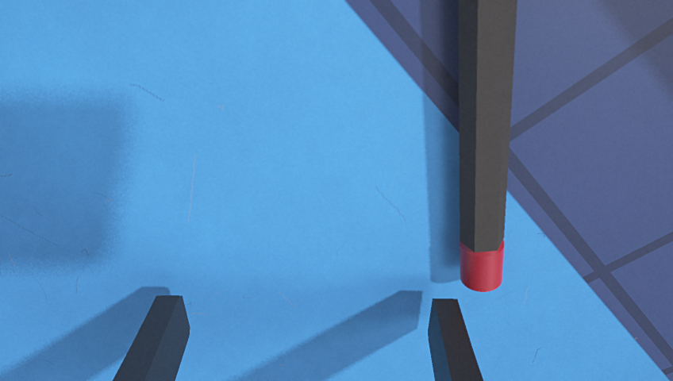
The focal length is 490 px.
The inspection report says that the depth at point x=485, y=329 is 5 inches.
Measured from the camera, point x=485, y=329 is 5 inches away.
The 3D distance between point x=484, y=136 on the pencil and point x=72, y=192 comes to 3 inches.
